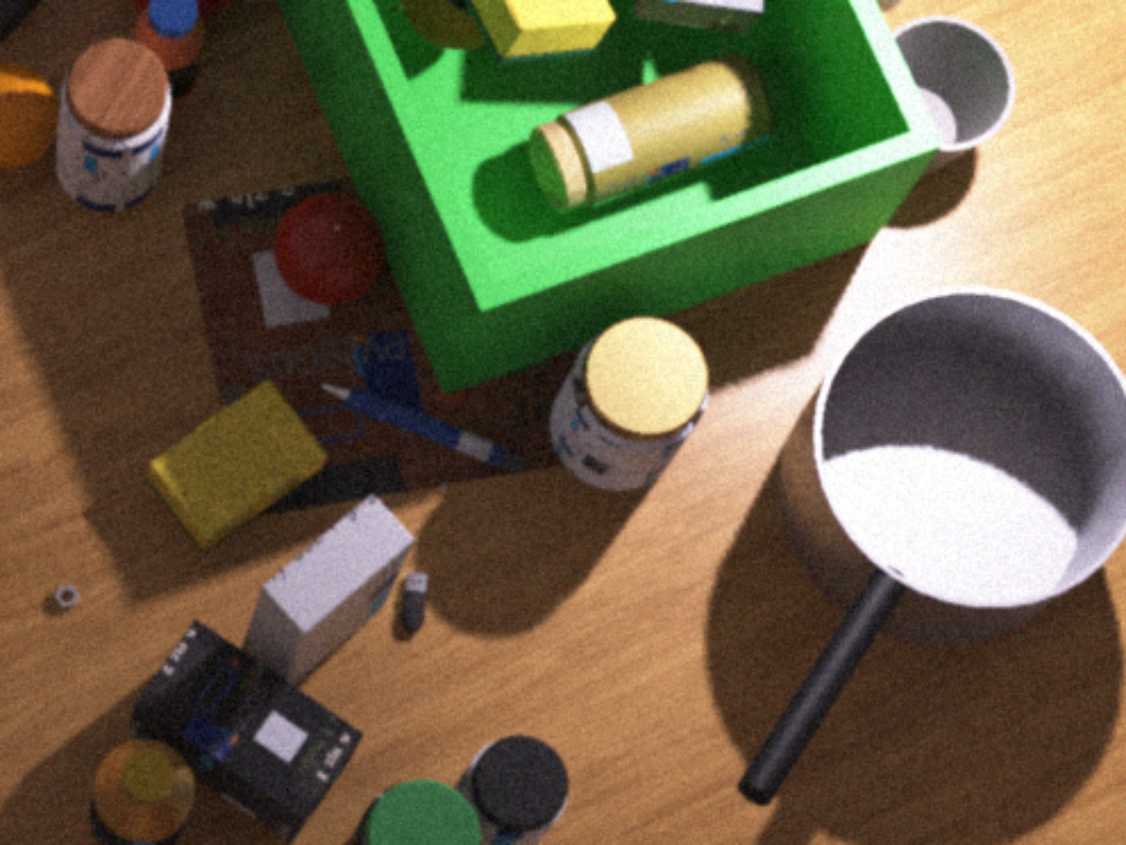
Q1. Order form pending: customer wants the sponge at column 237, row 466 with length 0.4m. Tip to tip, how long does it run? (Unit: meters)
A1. about 0.1m

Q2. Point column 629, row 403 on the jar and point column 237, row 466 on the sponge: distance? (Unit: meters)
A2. about 0.24m

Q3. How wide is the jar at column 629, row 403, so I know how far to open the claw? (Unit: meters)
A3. about 0.08m

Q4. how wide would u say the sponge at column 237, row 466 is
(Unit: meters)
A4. about 0.07m

